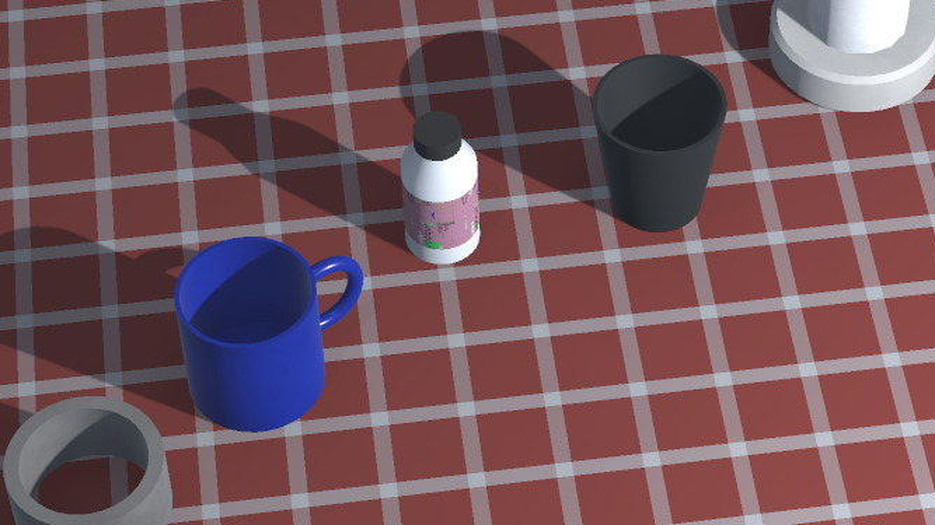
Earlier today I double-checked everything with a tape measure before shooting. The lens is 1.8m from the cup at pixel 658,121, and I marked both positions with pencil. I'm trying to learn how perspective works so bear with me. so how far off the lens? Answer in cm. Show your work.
Distance ≈ 180.0 cm, as given
Answer: 180.0 cm
